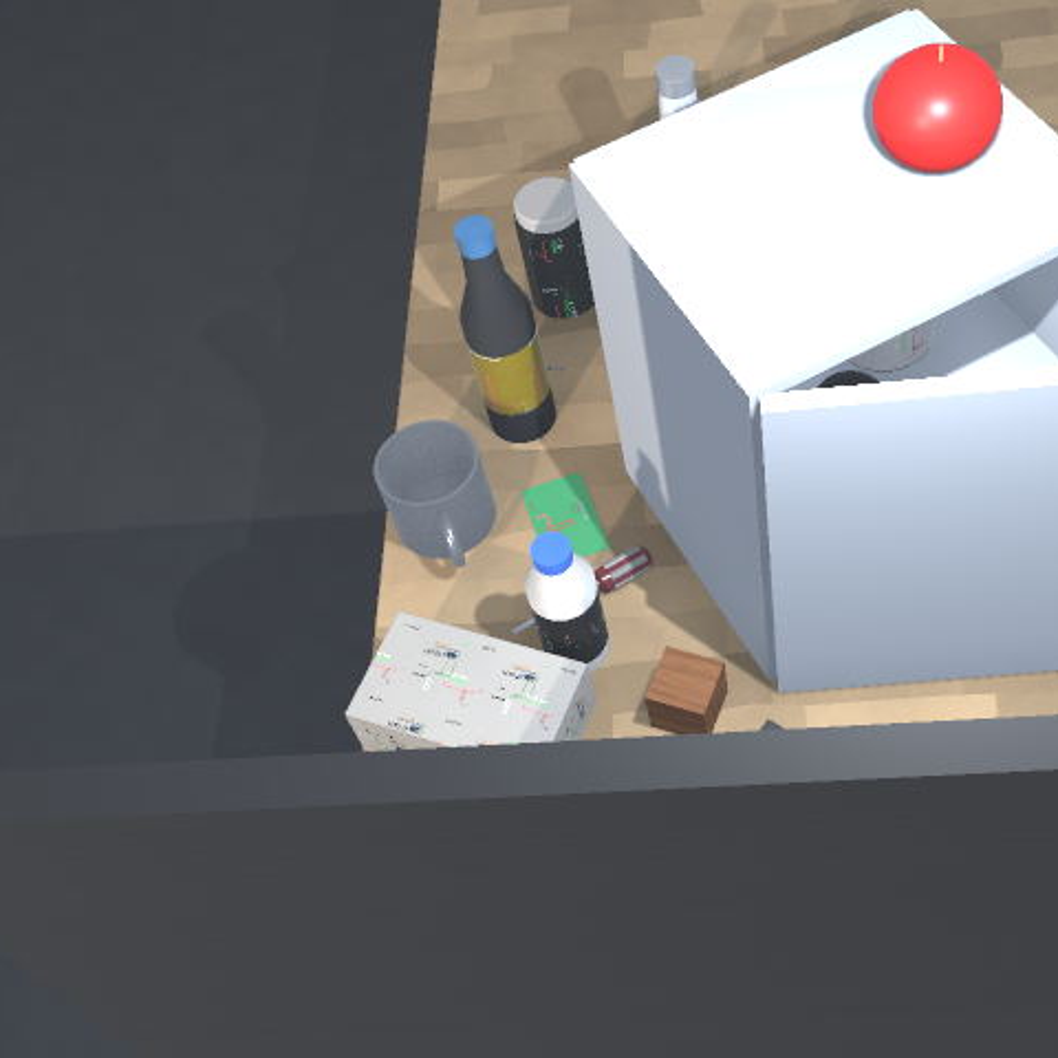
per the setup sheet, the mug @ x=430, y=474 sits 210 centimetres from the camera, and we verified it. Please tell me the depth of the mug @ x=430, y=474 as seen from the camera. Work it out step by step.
Distance from the camera ≈ 210.0 cm (your figure)
So the depth is 210.0 cm.
